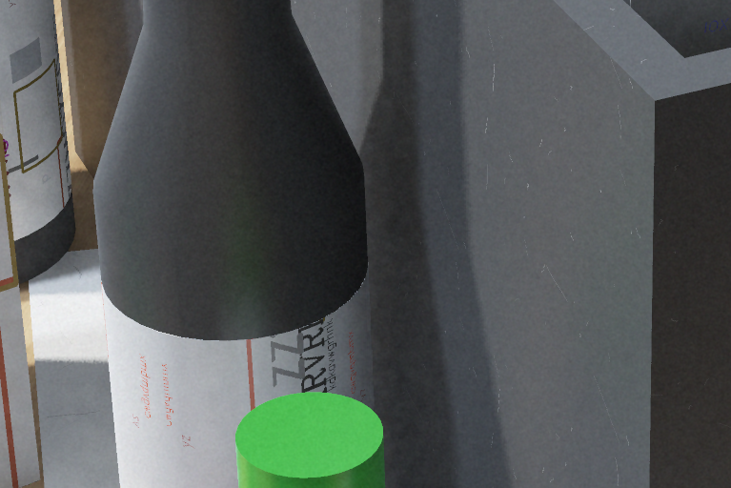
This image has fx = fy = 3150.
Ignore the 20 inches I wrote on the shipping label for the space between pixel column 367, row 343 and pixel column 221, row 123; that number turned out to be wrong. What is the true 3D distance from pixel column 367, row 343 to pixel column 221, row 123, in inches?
2.9 inches

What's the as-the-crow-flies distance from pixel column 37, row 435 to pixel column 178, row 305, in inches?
7.4 inches

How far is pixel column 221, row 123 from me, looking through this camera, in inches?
26.2 inches

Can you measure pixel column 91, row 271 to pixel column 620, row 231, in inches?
14.5 inches

